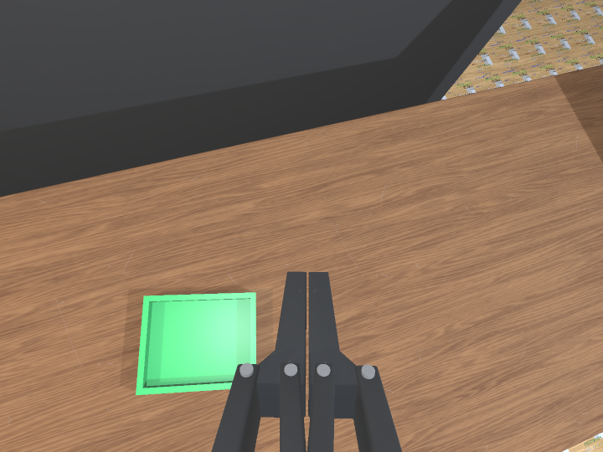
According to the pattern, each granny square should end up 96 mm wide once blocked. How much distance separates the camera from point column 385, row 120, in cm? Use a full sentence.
In camera coordinates, point column 385, row 120 has a depth of 53.4 centimetres.
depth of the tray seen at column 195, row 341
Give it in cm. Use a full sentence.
The camera is separated from the tray seen at column 195, row 341 by 41.3 centimetres.
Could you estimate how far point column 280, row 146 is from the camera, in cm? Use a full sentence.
The camera sees point column 280, row 146 at a depth of 50.1 centimetres.
